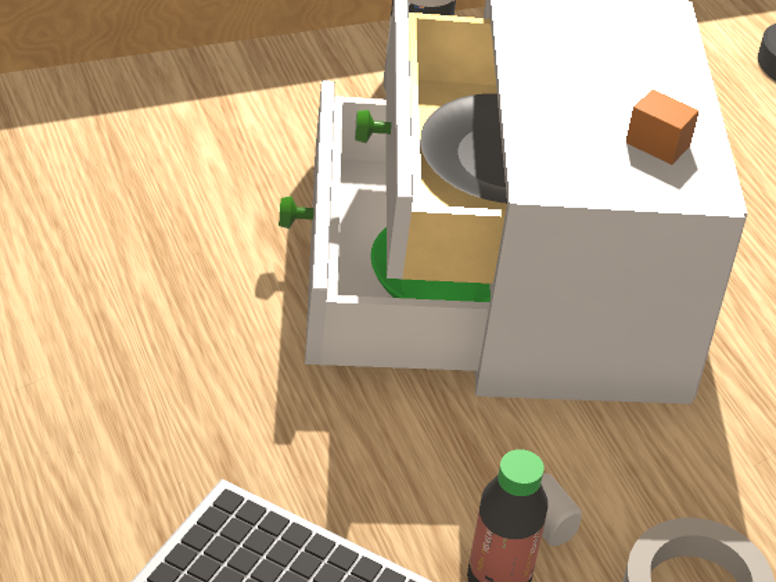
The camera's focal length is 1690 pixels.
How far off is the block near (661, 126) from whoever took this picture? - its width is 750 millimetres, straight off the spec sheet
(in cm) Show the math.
750 millimetres can't be right, so I'll go by the picture.
Physical size: about 4.9 cm
Edges: (632, 113), (690, 140)
Size in pixels = sqrt((690 - 632)^2 + (140 - 113)^2) = 64 px
Distance = focal length * physical size / size in pixels = 1690 * 4.9 / 64 = 129.4 cm
